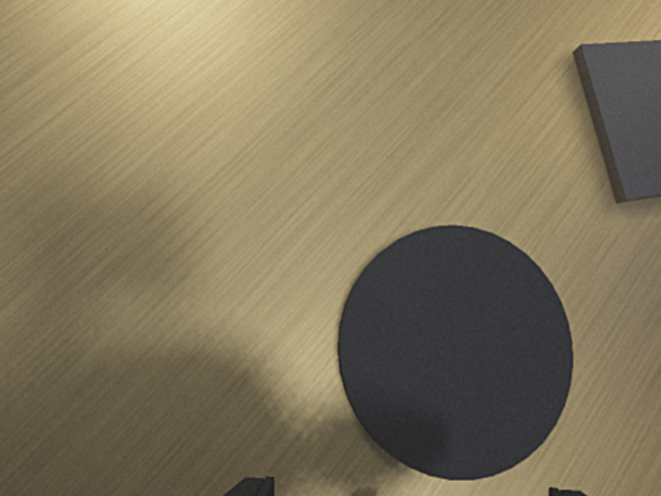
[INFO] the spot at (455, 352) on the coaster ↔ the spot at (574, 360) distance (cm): 5
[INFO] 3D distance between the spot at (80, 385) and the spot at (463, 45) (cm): 19
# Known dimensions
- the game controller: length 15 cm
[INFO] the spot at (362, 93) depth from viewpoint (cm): 19
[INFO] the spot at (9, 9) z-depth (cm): 17
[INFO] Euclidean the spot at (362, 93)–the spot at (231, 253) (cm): 8
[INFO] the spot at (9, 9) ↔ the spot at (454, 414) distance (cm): 20
